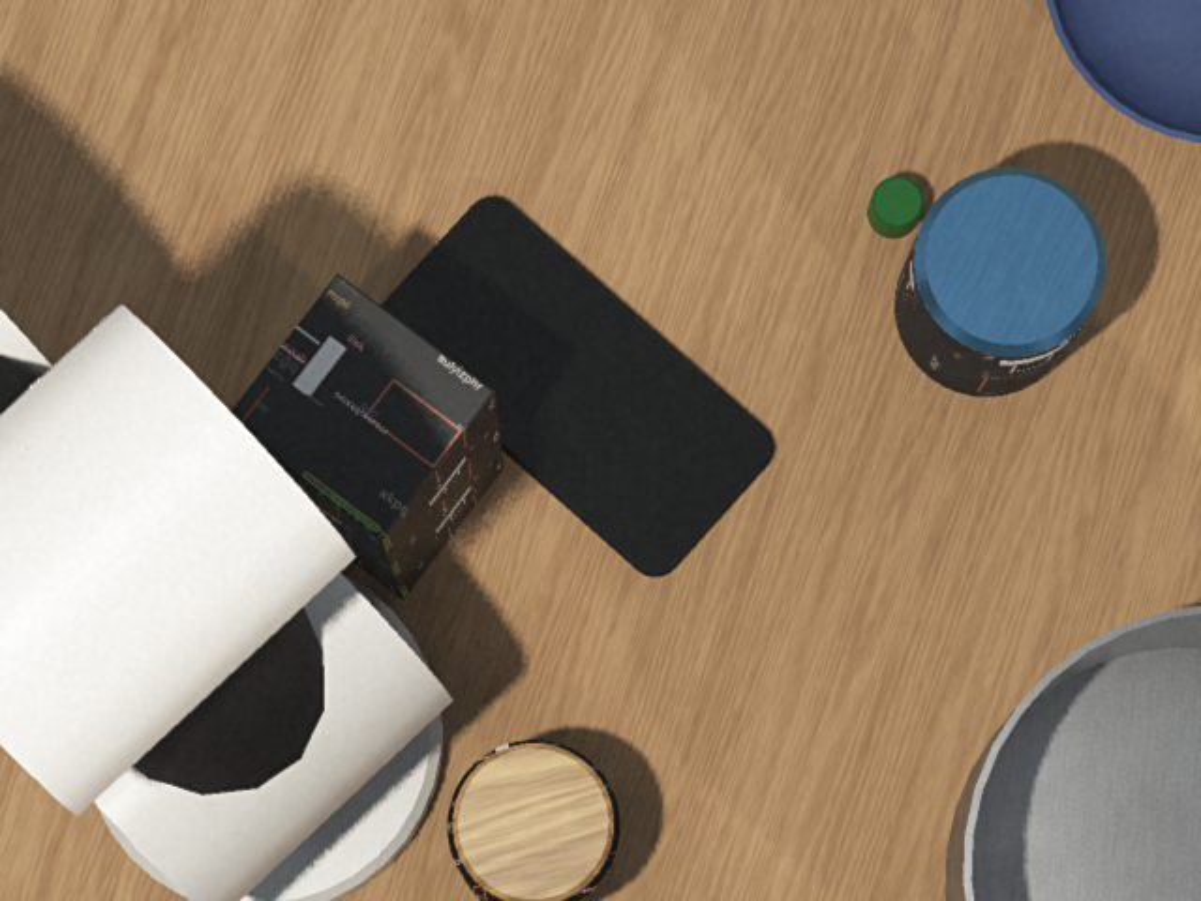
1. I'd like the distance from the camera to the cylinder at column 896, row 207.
1.75 m
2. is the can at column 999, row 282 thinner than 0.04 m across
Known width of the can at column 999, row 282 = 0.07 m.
no
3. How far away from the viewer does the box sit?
1.51 m
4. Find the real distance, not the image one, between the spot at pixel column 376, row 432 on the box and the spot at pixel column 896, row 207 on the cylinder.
0.29 m
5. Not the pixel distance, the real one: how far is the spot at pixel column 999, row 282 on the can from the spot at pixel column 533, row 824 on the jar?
0.27 m
